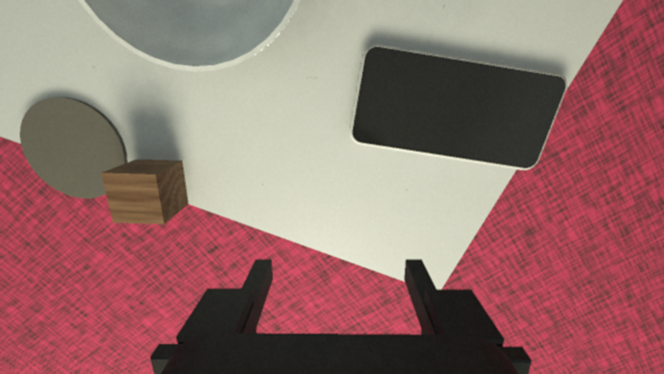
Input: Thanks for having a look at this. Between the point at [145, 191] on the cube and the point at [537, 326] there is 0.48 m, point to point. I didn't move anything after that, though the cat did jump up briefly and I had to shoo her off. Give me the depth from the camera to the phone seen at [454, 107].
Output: 0.291 m
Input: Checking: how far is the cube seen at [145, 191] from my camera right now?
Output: 0.285 m
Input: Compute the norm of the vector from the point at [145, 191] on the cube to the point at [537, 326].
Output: 0.48 m
